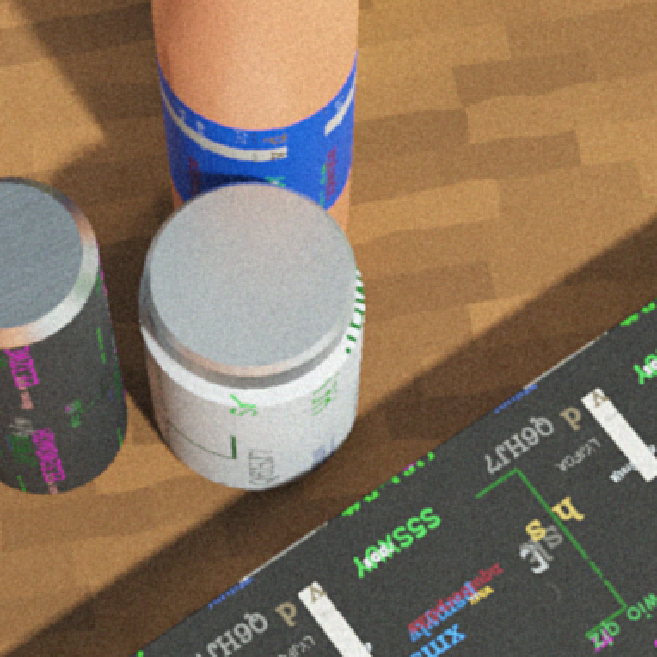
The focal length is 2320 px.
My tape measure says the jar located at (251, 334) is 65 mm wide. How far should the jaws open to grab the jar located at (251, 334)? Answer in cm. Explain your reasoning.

Actual span ≈ 6.5 cm (as stated)
Answer: 6.5 cm
